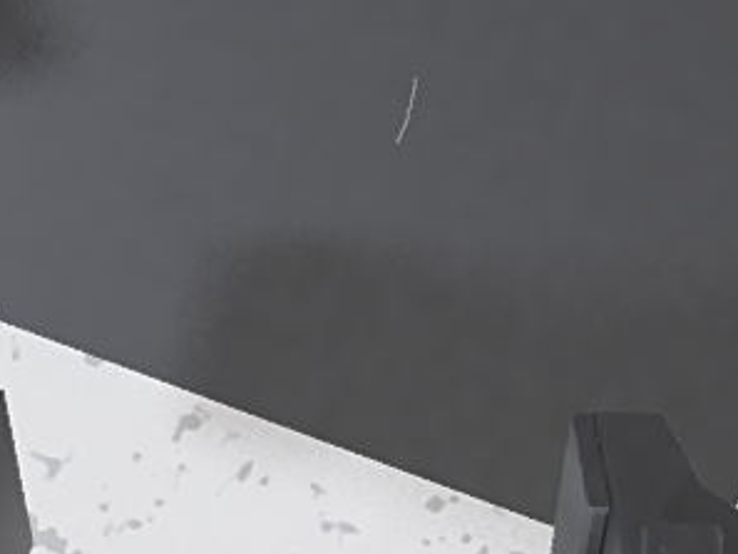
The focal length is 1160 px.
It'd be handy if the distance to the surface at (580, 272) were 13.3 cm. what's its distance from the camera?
17.9 cm
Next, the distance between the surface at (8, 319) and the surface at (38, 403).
1.4 cm
